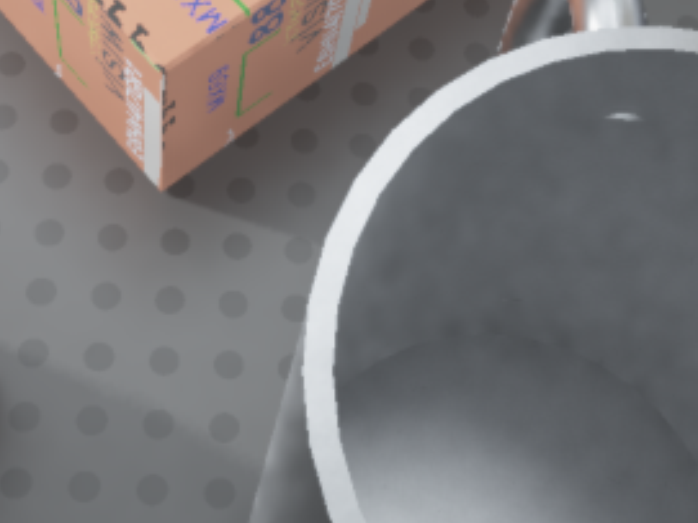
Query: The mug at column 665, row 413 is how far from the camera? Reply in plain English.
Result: The mug at column 665, row 413 has a depth from the camera of 263 mm.
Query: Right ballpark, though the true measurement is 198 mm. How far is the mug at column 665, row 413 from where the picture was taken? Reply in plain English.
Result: Relative to the camera, the mug at column 665, row 413 sits at a depth of 198 mm.
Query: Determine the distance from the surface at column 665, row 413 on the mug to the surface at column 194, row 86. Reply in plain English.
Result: As the crow flies, the surface at column 665, row 413 on the mug to the surface at column 194, row 86 is 76 mm.
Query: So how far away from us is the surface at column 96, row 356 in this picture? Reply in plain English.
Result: In camera coordinates, the surface at column 96, row 356 has a depth of 196 mm.
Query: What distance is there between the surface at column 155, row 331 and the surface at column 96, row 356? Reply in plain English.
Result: From the surface at column 155, row 331 to the surface at column 96, row 356 it is 8 mm.
